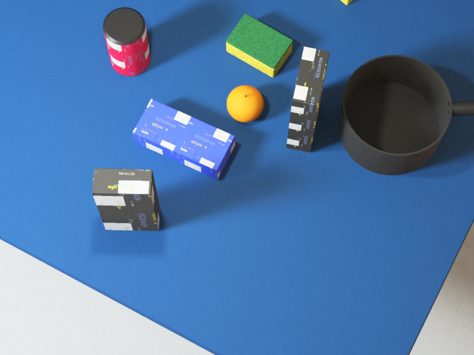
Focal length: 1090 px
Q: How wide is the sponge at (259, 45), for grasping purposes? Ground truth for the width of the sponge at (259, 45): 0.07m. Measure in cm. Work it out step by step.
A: True size = 7.0 cm (from the question)
There's nothing to calculate: the width is 7.0 cm.
